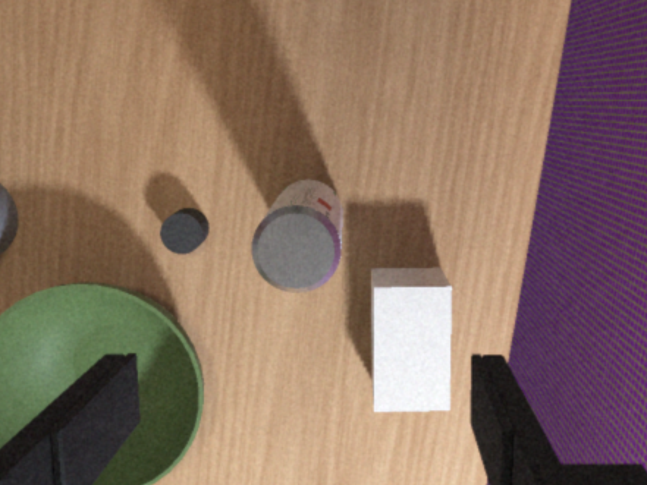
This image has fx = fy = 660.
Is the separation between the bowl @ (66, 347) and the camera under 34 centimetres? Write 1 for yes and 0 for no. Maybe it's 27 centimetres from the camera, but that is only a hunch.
0
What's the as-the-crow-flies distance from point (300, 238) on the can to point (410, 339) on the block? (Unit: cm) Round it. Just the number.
14
